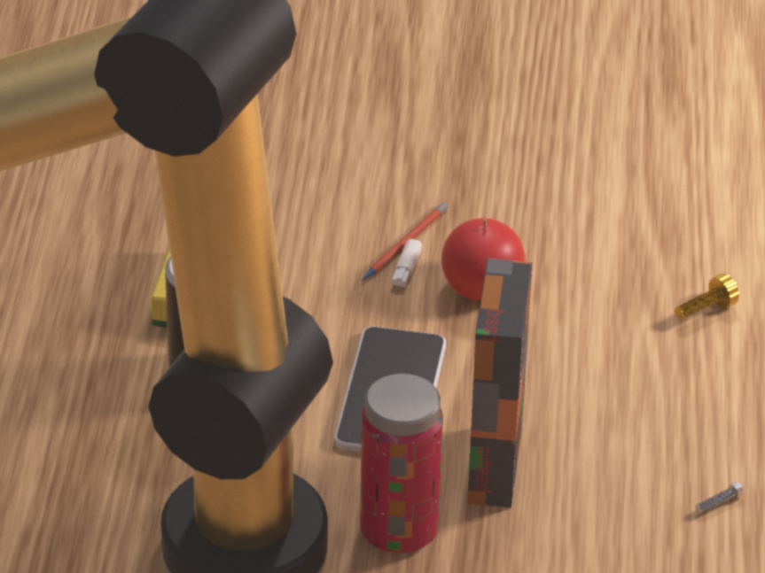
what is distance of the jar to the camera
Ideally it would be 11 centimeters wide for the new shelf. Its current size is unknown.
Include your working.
Actual size ≈ 6.1 cm
Edge pixels: (361, 462), (441, 464)
Apparent size = √((441 - 361)² + (464 - 462)²) = 80 px
Focal length ≈ 3000 px
Distance from the camera = focal length × actual size / apparent size = 3000 × 6.1 / 80 = 228.8 cm
